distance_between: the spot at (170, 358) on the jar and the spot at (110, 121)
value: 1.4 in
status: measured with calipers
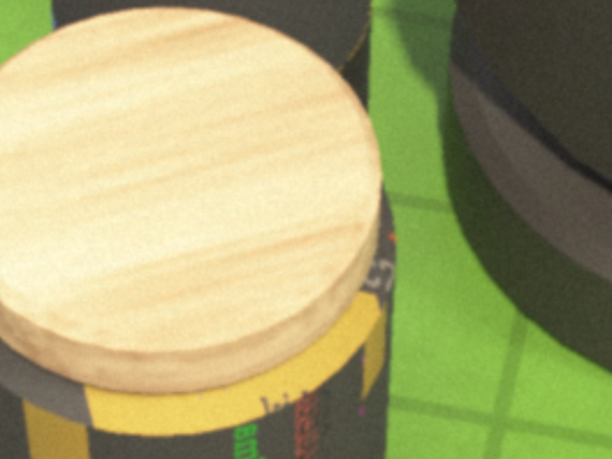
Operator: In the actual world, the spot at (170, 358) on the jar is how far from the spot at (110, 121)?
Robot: 1.4 in
